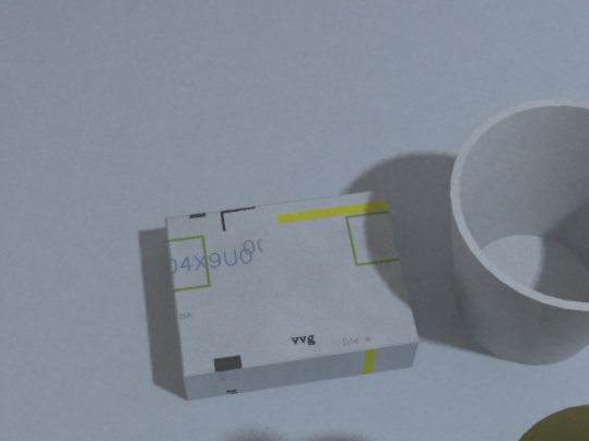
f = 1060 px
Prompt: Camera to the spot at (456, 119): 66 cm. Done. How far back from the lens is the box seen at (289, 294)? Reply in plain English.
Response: The depth is 55.8 cm.

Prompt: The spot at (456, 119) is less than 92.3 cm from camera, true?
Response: Yes

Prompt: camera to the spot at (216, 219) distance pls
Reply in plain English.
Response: It's 58 cm away.

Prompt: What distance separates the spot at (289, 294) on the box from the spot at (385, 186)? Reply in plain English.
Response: 11.3 cm

